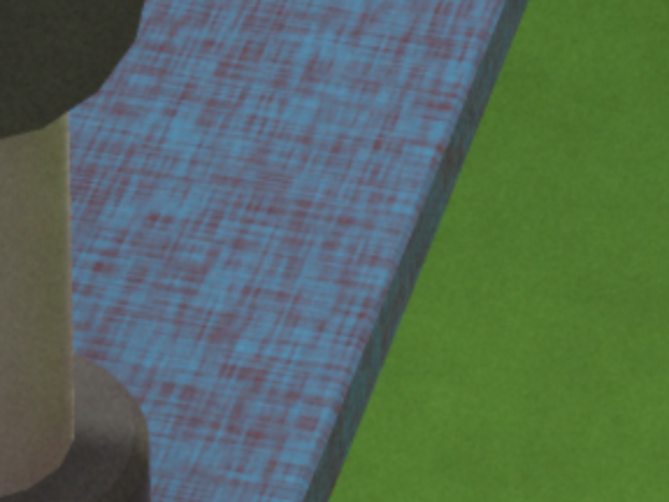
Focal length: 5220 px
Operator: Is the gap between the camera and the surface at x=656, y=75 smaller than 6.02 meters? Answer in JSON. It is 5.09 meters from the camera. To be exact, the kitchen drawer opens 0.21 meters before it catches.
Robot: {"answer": true}
